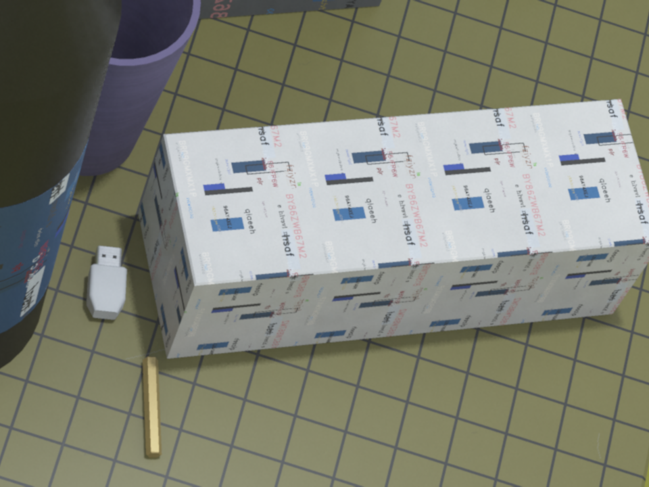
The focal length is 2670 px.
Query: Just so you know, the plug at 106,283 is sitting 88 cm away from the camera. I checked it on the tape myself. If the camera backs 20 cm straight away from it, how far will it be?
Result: 108 cm
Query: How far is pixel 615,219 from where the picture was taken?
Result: approx. 87.9 cm
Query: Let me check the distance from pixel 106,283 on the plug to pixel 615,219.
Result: approx. 16.9 cm
